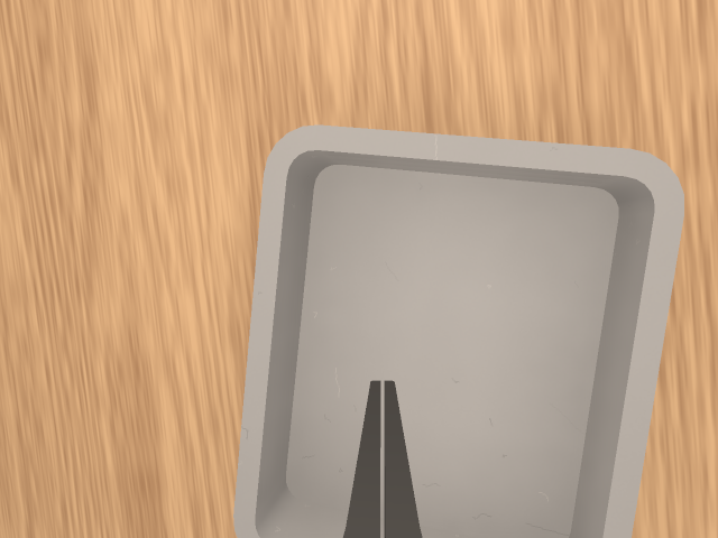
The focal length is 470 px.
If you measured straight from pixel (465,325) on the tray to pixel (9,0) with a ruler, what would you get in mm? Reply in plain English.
roughly 205 mm
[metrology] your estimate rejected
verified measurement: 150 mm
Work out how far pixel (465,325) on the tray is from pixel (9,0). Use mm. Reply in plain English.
150 mm
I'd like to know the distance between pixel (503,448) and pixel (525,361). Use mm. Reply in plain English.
22 mm
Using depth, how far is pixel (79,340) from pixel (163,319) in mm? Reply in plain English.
I get 27 mm.
